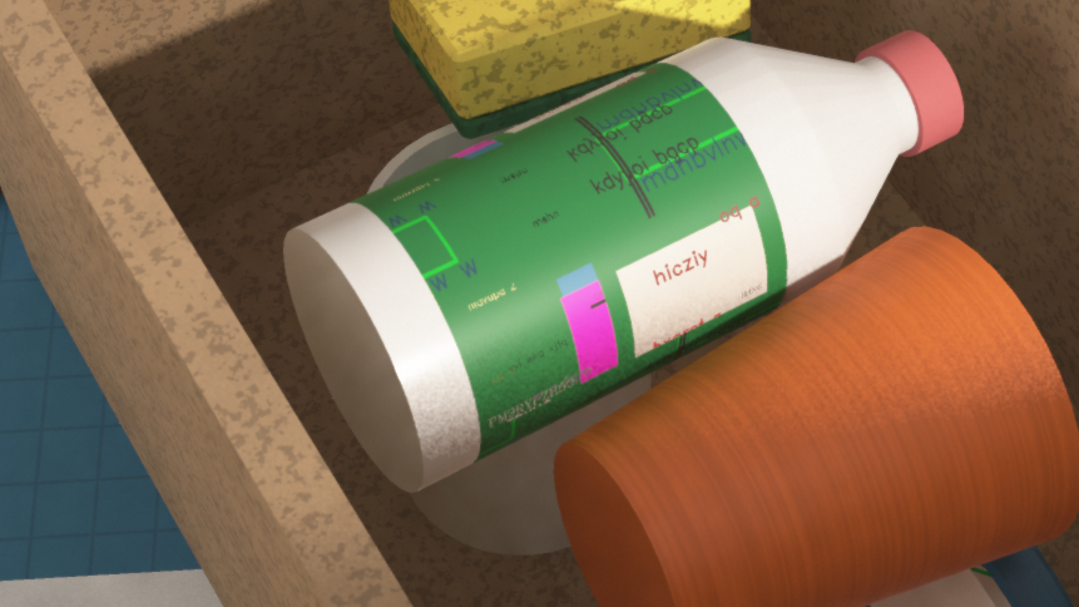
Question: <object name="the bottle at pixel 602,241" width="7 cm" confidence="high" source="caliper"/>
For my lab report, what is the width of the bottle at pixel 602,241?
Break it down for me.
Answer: Actual size = 7.0 cm (your figure)
So the width is 7.0 cm.
